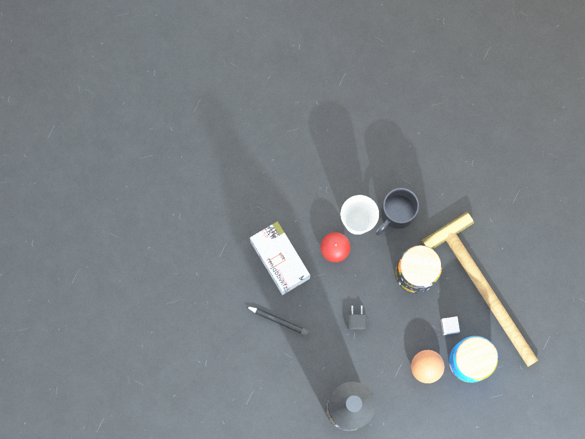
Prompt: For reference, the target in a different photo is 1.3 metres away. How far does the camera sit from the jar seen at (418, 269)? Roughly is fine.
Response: about 3.3 metres

